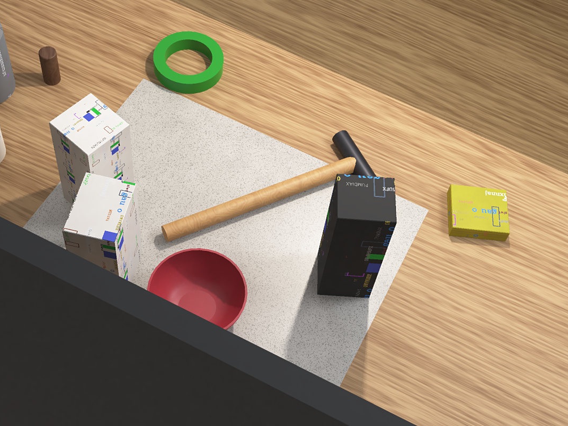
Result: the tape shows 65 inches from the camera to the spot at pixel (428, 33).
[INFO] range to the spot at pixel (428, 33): 65 inches
